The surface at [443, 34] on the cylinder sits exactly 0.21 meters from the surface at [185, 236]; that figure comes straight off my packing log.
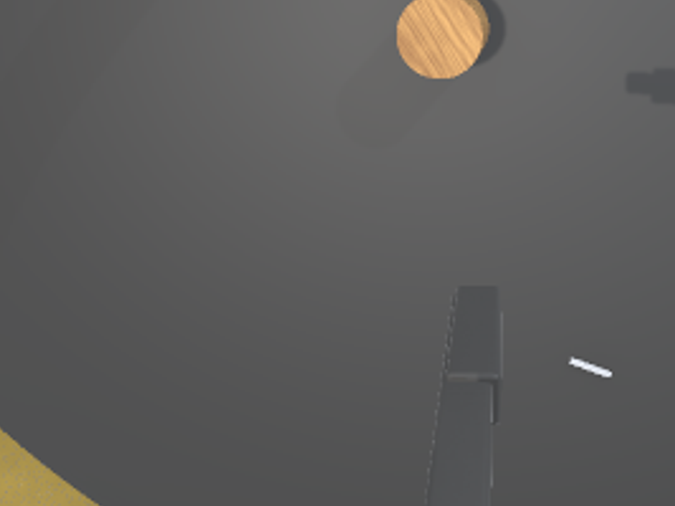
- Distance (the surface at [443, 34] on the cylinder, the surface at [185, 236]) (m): 0.21
